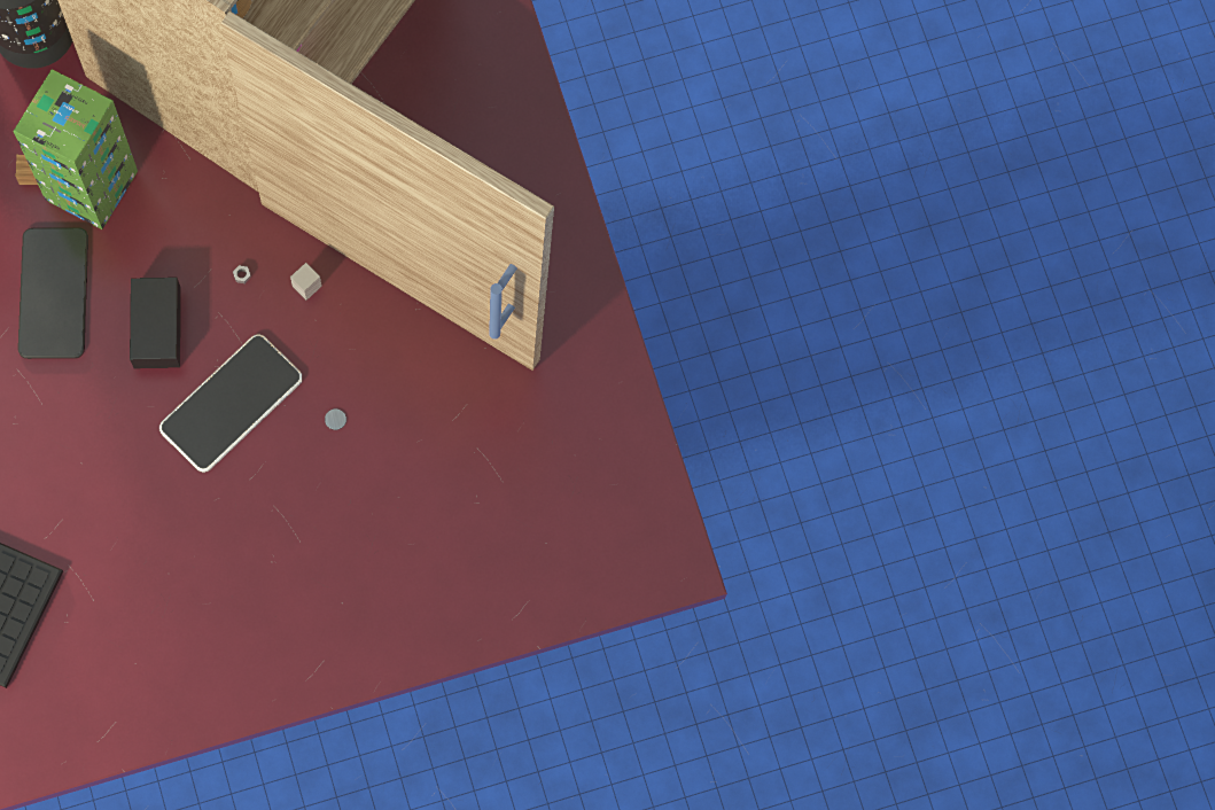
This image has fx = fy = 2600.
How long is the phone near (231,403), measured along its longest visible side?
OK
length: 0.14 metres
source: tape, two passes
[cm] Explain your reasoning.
True span = 14.0 cm (as stated)
No estimate is needed, so the answer is 14.0 cm.
